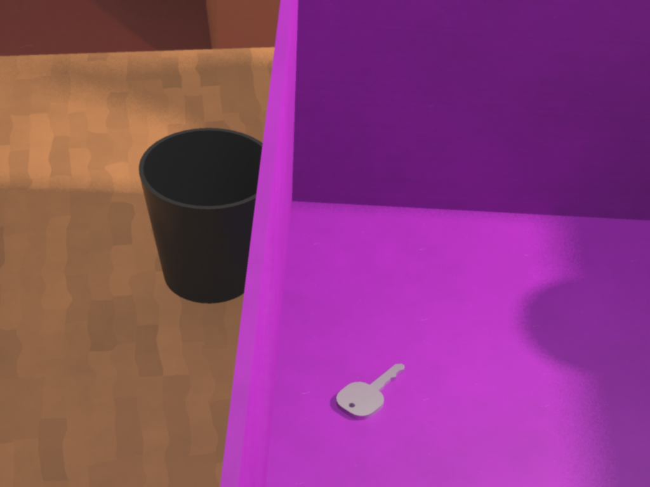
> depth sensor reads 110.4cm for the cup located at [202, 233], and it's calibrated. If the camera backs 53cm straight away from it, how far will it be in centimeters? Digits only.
163.4
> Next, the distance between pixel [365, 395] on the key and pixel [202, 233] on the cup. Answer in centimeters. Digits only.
17.6
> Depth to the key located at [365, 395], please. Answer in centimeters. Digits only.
107.7
